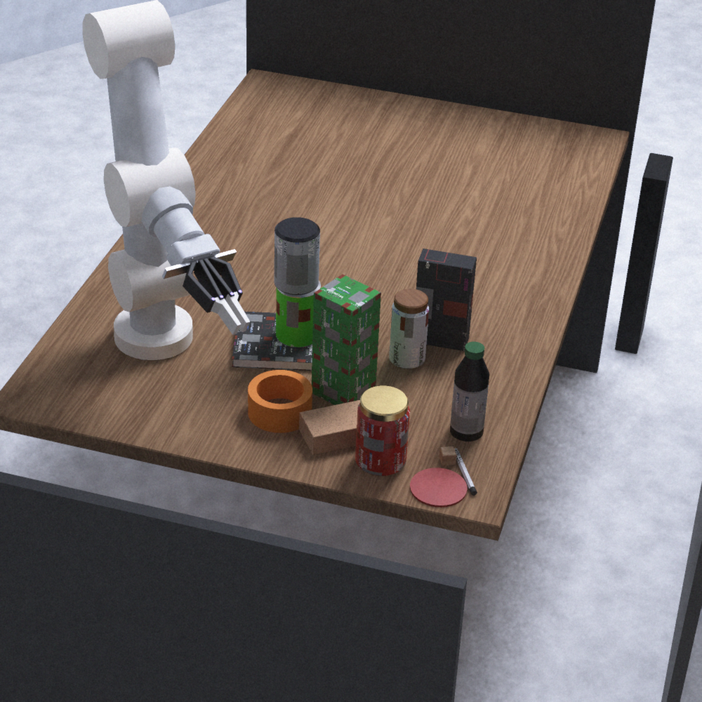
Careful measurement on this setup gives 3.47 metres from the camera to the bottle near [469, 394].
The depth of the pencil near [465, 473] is 3.44 metres.
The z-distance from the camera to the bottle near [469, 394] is 3.47 metres.
